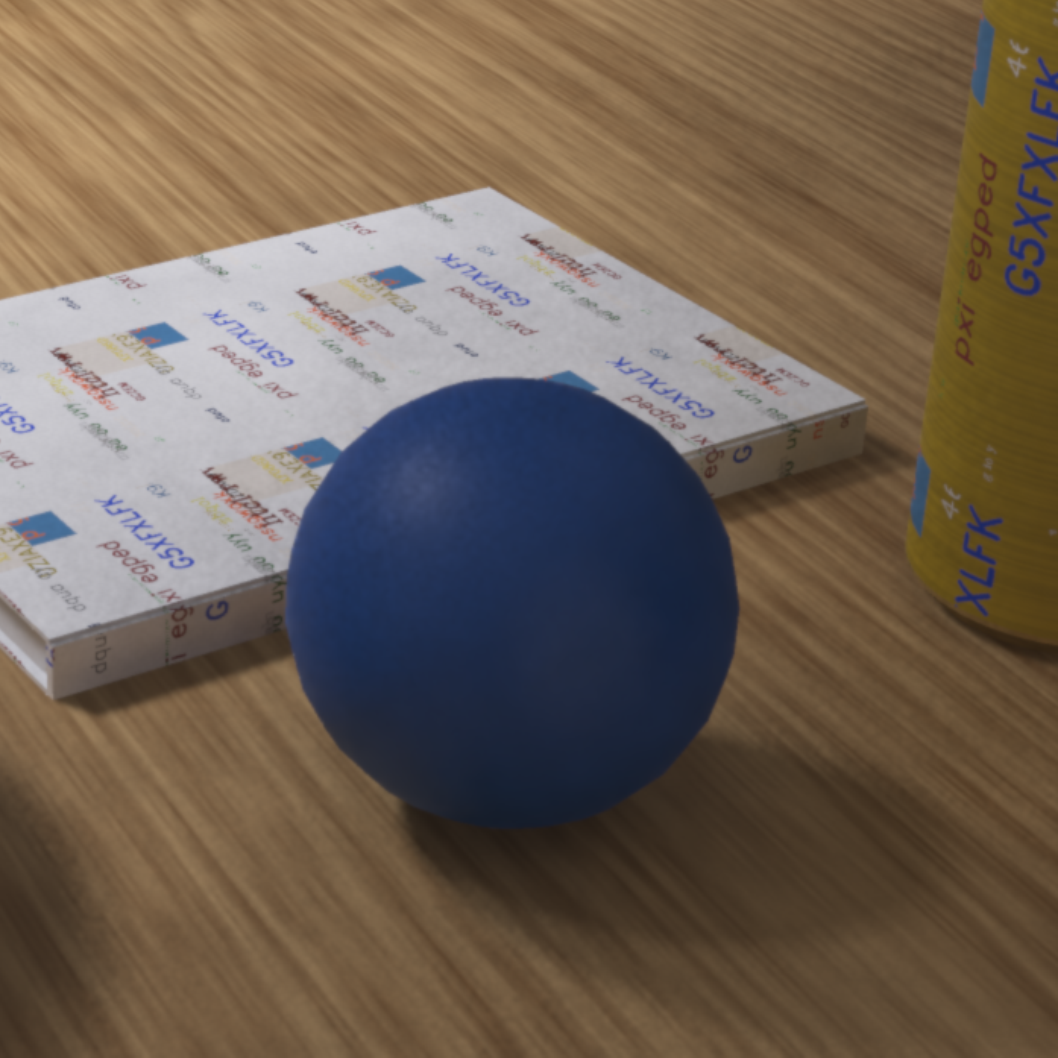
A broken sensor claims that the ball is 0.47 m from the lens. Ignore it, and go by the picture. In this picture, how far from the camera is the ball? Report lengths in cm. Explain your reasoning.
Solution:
Physical size: about 6.5 cm
Edges: (286, 602), (738, 602)
Size in pixels = 738 - 286 = 452 px
Focal length: about 2900 px
Distance = focal length * physical size / size in pixels = 2900 * 6.5 / 452 = 41.7 cm
